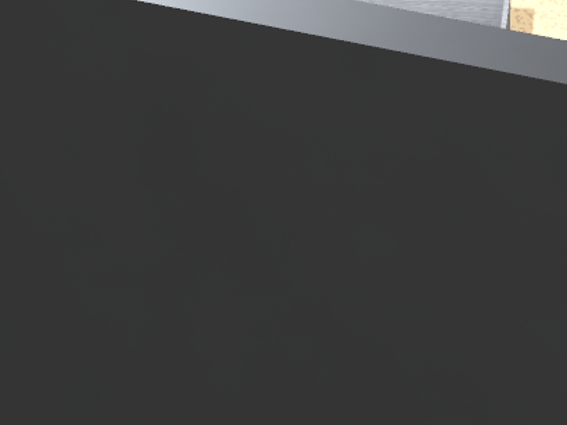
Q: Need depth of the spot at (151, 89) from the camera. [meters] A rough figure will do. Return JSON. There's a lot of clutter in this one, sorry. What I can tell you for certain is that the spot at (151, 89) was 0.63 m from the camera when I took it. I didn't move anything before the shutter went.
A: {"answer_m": 0.63}
